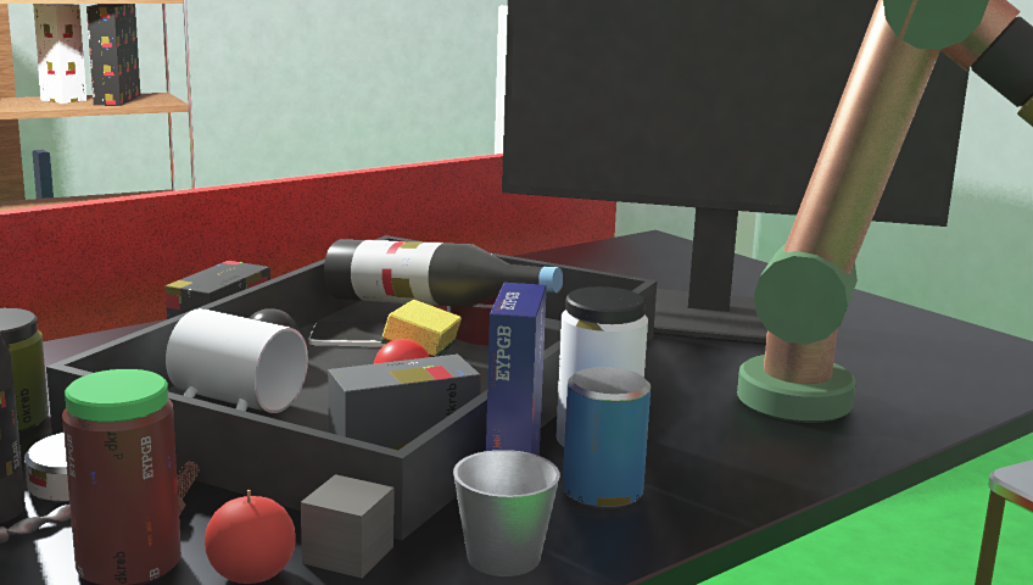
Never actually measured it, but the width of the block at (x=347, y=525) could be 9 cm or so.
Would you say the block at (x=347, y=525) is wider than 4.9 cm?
yes
